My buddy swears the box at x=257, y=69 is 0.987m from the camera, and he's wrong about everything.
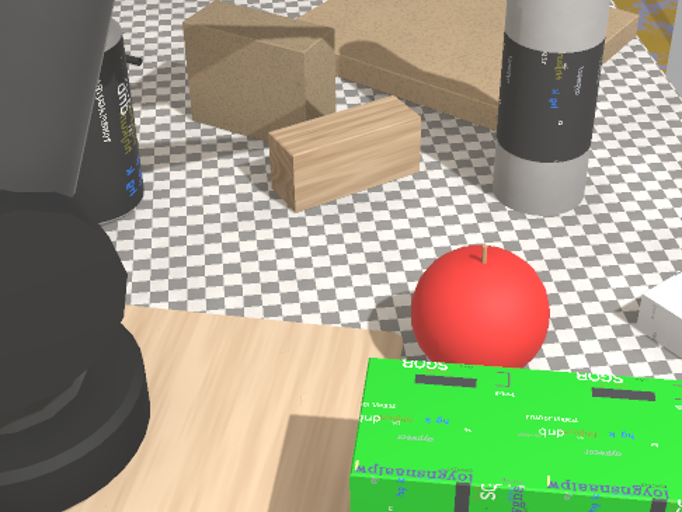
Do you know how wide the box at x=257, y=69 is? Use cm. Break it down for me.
Distance from the camera ≈ 79.4 cm
Endpoints: (187, 57), (334, 93)
Apparent size = √((334 − 187)² + (93 − 57)²) = 151 px
Focal length ≈ 1150 px
Physical size = distance from the camera × apparent size / focal length = 79.4 × 151 / 1150 = 10.4 cm
